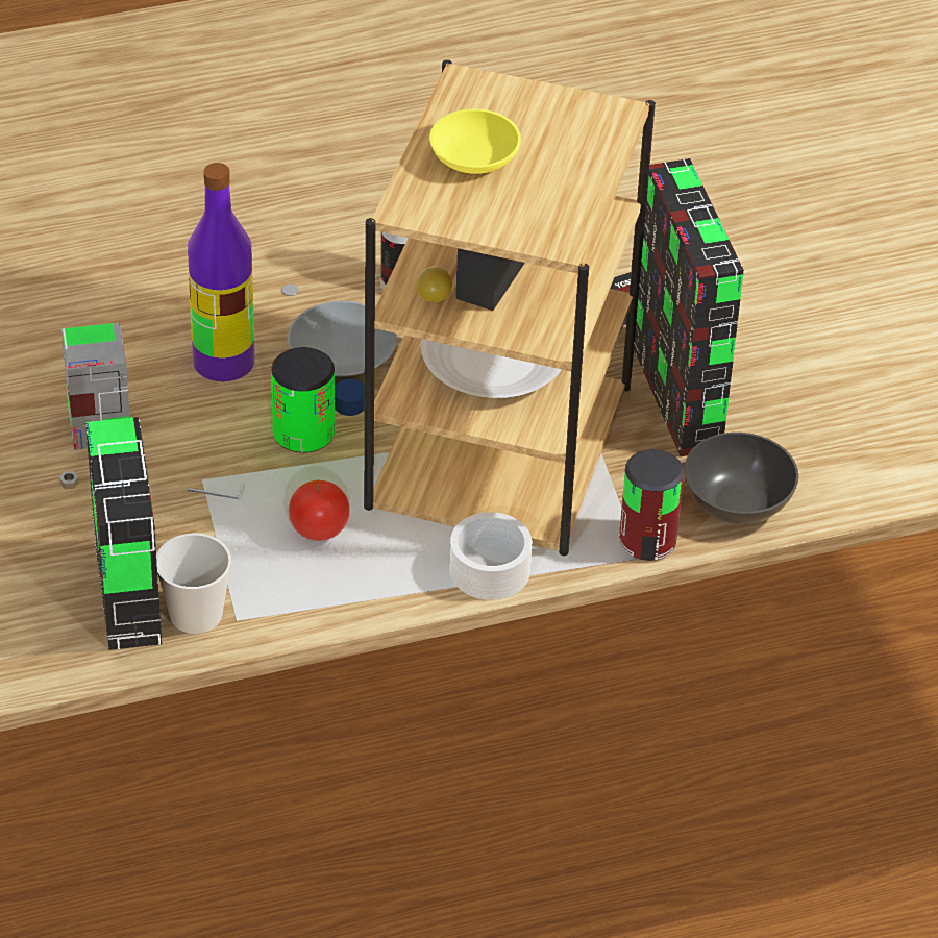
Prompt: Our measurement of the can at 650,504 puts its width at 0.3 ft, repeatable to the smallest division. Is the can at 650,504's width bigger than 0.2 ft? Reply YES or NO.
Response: YES

